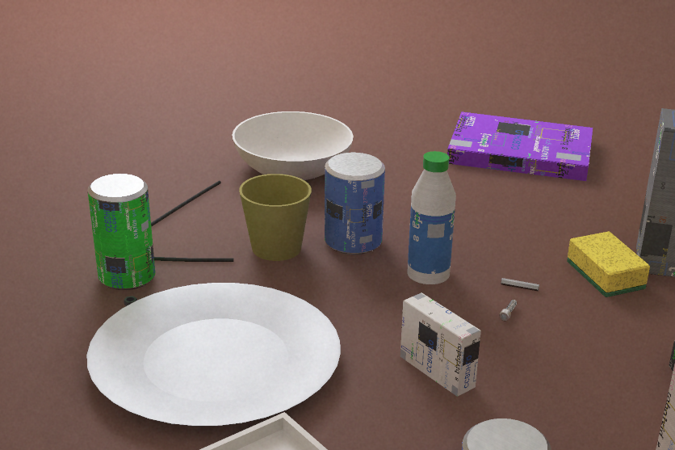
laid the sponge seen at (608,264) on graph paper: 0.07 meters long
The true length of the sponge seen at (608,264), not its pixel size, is 0.07 meters.
